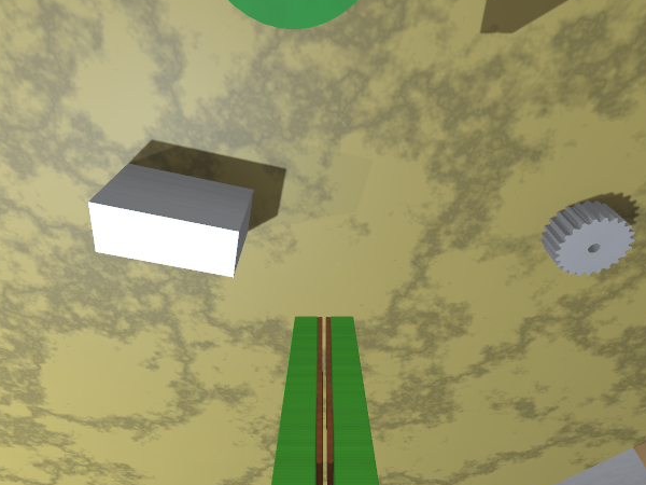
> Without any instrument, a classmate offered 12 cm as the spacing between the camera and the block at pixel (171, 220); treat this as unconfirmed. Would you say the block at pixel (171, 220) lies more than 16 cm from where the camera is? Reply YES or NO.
YES
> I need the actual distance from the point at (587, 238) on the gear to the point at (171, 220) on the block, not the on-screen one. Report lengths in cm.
27.3 cm
